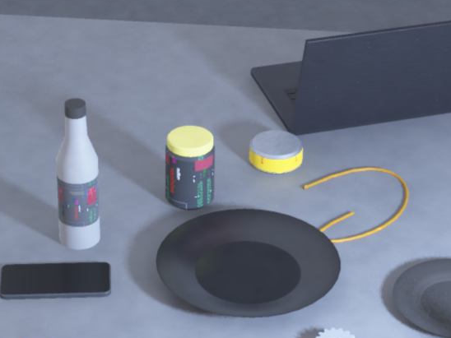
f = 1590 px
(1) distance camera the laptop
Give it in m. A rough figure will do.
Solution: approx. 2.6m
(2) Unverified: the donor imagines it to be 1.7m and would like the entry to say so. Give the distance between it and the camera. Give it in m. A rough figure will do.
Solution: approx. 2.6m
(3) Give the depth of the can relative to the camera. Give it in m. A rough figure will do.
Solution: approx. 2.5m
